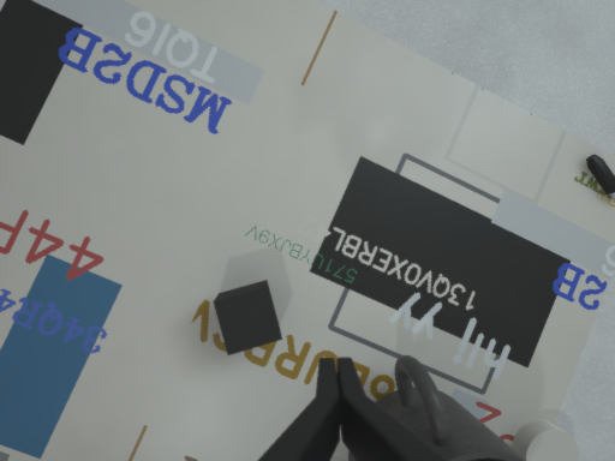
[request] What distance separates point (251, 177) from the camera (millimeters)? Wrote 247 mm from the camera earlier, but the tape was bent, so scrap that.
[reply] ~253 mm
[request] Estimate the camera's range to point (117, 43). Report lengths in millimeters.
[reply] ~244 mm
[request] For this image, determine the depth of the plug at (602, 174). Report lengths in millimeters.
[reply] ~275 mm
